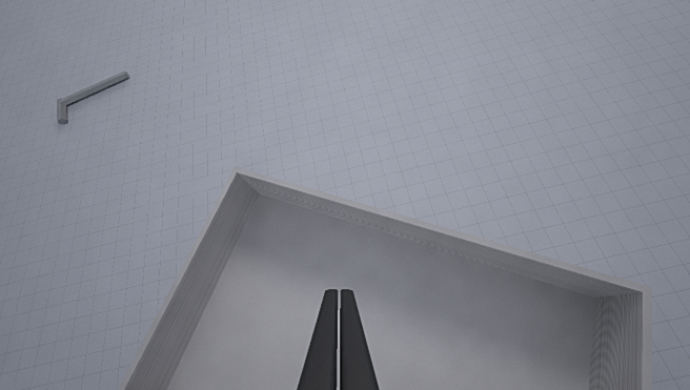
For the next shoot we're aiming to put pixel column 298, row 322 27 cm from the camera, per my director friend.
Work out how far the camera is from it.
22.4 cm
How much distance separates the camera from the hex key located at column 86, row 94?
33.5 cm
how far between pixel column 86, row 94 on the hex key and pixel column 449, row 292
41.2 cm
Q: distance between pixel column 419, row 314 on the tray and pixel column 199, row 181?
21.2 cm
